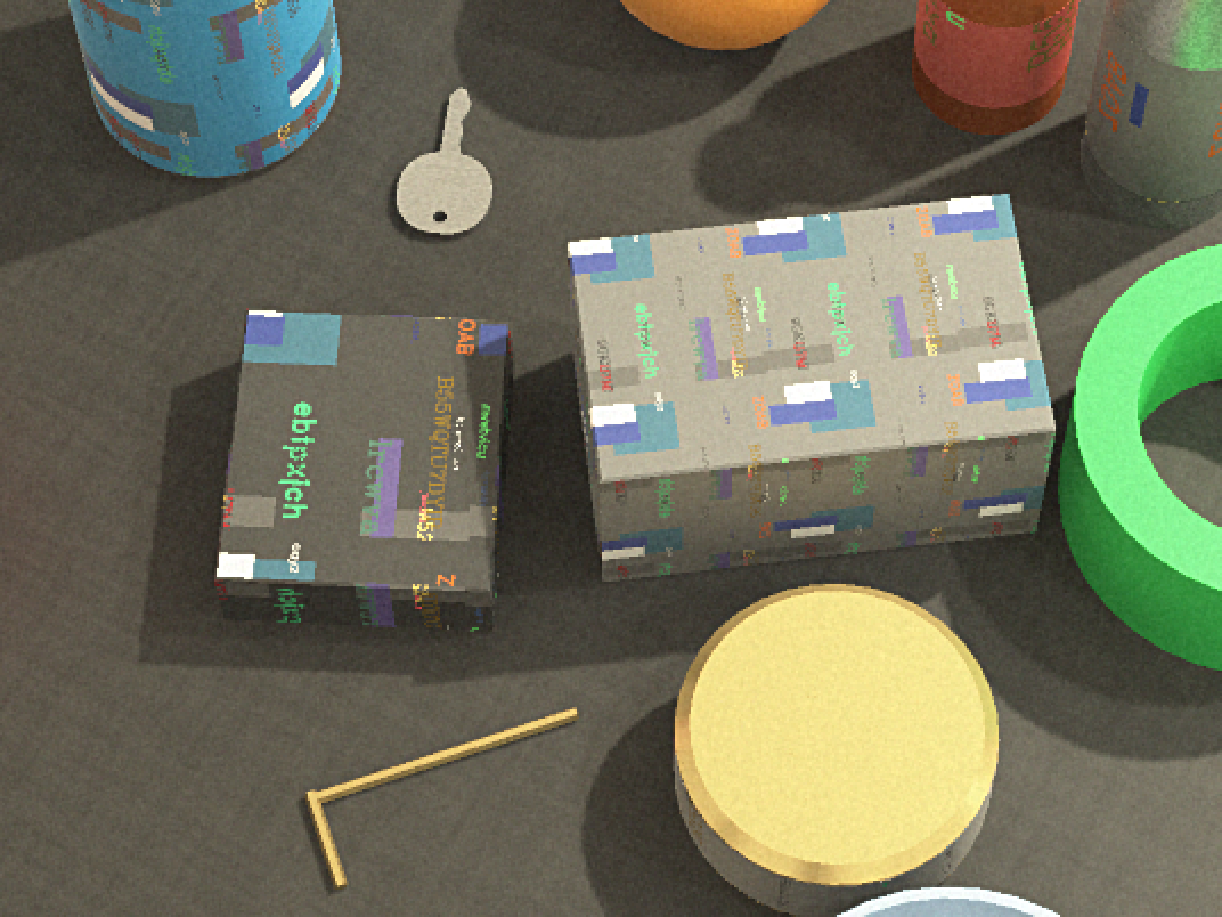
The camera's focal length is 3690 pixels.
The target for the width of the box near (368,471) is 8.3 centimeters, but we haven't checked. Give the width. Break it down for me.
Distance ≈ 100.6 cm
Opposite edges: (229, 463), (505, 476)
Size in pixels = √((505 − 229)² + (476 − 463)²) = 276 px
True size = distance × size in pixels ÷ focal length = 100.6 × 276 ÷ 3690 = 7.5 cm
